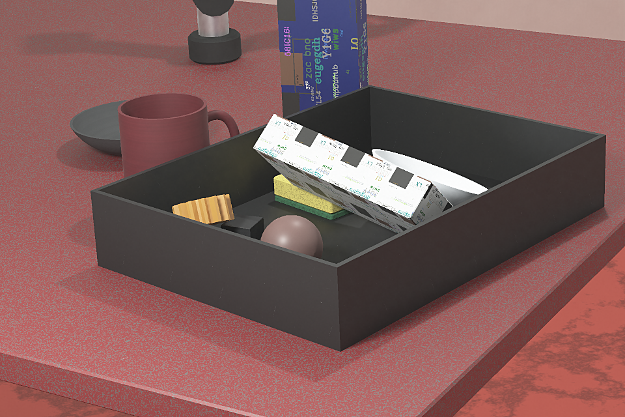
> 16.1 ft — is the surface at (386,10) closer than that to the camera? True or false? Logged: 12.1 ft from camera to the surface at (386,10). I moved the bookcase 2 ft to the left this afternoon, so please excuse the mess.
true
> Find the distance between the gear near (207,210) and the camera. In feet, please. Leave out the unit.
4.1
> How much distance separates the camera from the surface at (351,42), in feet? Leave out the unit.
4.9
